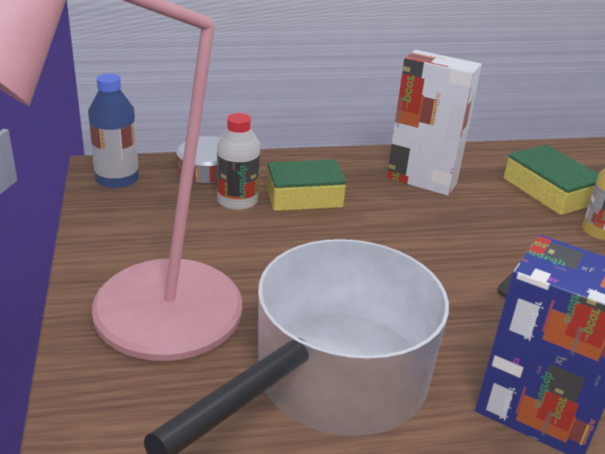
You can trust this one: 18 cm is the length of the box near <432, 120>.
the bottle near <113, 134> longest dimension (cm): 15.1
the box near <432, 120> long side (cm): 18
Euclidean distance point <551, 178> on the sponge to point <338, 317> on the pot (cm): 39.1
